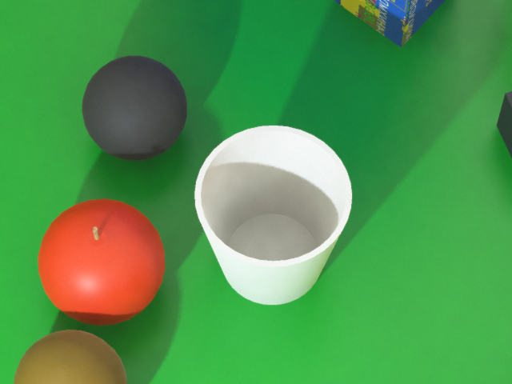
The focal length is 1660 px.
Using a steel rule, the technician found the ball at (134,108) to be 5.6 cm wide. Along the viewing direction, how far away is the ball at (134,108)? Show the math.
Actual size = 5.6 cm (your figure)
Edges: (82, 108), (186, 108)
Size in the image = 186 − 82 = 104 px
Depth = focal length × actual size ÷ size in the image = 1660 × 5.6 ÷ 104 = 89.4 cm
